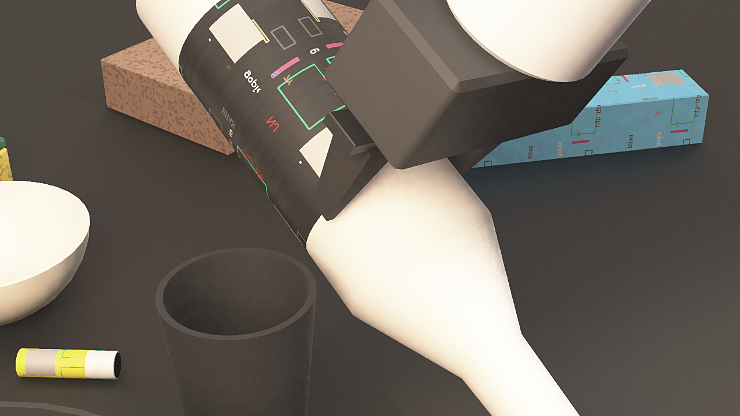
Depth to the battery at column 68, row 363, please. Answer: About 58.4 centimetres from the camera.
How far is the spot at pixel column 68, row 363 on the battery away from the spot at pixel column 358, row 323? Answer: approx 15.2 centimetres
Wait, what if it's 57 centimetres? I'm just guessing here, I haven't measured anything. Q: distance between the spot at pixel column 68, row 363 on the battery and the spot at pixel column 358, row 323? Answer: roughly 15.2 centimetres
